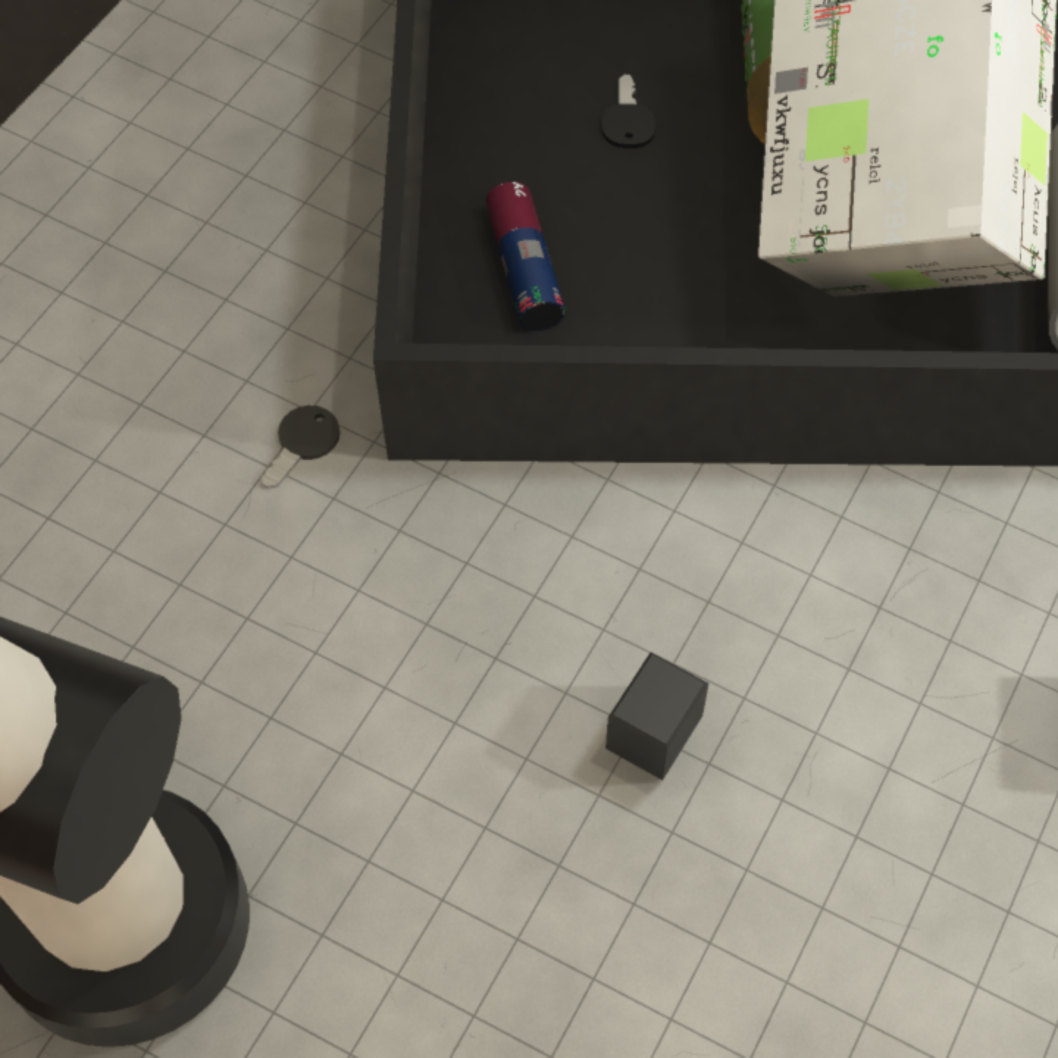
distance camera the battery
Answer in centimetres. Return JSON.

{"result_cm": 79.4}

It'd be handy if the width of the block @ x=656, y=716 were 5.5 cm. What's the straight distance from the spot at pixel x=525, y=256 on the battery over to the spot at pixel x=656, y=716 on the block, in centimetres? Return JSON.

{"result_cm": 23.3}

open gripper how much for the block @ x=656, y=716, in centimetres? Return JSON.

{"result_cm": 3}

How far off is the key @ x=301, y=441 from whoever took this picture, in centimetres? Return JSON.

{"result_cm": 76.1}

